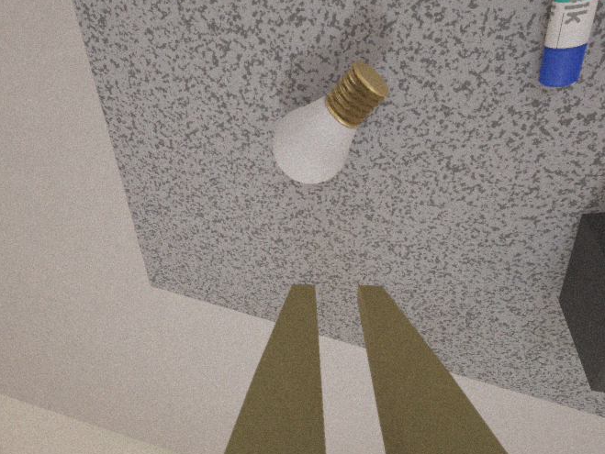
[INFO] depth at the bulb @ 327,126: 128 millimeters
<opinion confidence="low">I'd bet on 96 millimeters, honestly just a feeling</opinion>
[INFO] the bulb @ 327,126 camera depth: 128 millimeters
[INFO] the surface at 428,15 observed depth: 120 millimeters
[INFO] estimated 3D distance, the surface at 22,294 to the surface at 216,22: 2401 millimeters
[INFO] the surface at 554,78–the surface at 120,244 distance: 1513 millimeters
